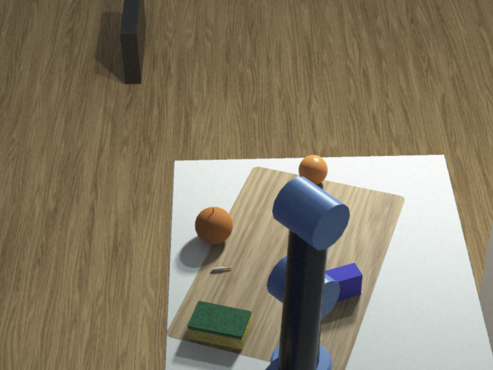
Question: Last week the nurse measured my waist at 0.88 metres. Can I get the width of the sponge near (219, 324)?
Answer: Probably around 0.07 metres.

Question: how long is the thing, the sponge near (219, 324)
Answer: It's 0.1 metres long.

